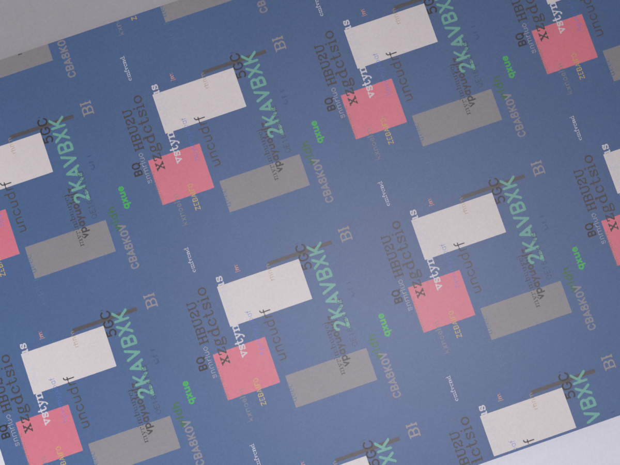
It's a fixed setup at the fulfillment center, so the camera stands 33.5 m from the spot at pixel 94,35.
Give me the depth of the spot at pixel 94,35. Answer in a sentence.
That 33.5 m doesn't fit this picture. I'd estimate 33.5 cm.

